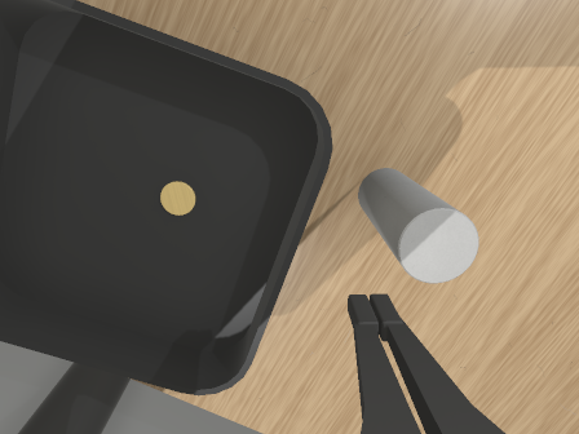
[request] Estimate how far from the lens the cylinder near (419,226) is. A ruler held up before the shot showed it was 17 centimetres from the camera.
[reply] 17 centimetres
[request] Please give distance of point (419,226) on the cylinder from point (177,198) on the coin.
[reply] About 15.7 centimetres
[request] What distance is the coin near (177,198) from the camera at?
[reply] About 25.8 centimetres
